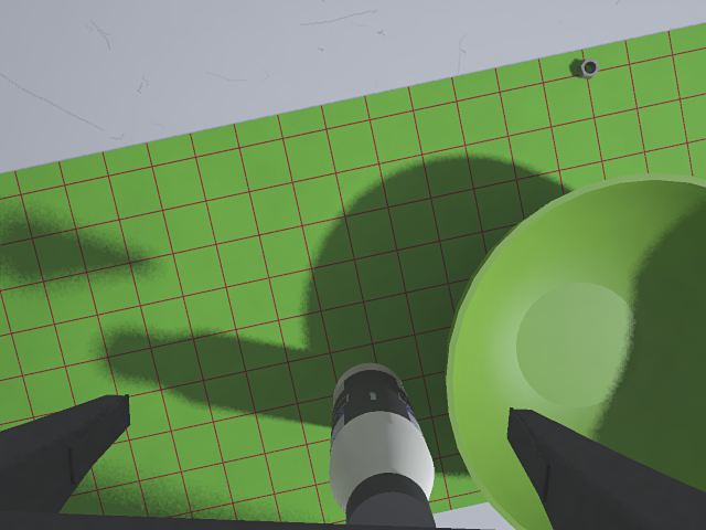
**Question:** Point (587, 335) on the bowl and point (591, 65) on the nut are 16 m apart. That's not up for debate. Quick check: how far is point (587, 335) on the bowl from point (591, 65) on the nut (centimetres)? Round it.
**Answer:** About 16 centimetres, going by the photo. Is 16 m a typo?

